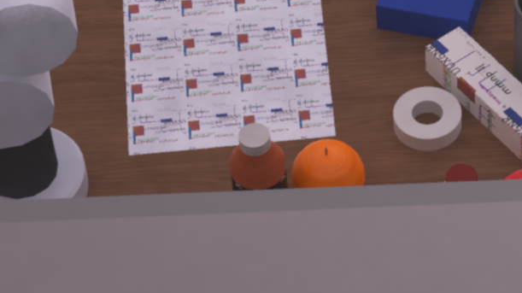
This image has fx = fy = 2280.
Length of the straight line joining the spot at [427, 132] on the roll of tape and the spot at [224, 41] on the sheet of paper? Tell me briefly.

Just about 0.26m.

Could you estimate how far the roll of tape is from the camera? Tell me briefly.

It's 2.3m away.

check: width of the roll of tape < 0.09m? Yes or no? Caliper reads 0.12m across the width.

no

